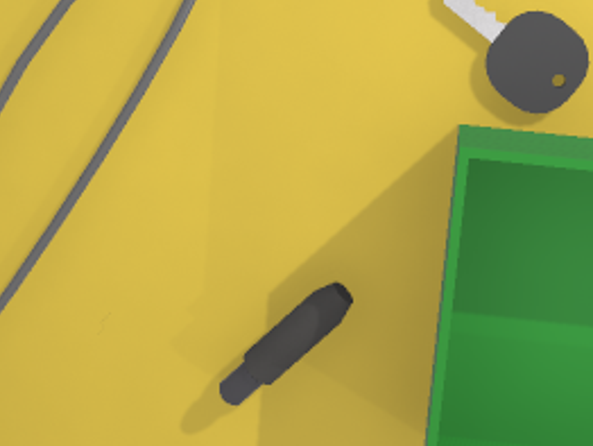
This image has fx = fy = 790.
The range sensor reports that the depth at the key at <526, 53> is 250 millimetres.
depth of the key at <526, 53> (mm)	250
